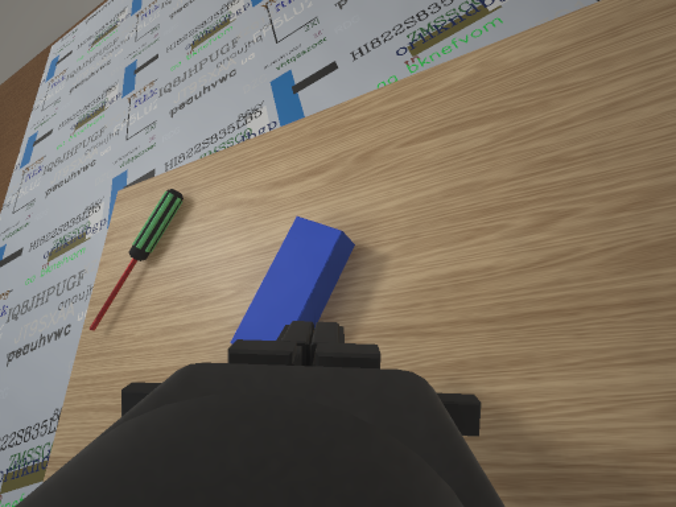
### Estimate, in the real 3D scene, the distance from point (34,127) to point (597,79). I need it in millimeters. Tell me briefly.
It's about 731 millimetres.

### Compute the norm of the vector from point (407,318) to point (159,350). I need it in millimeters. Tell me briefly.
Roughly 190 millimetres in a straight line.

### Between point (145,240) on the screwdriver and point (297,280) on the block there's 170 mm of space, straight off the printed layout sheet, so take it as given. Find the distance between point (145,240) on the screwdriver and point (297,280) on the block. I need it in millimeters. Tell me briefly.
No need to estimate: it's 170 millimetres.

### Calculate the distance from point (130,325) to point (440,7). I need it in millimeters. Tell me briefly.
362 millimetres

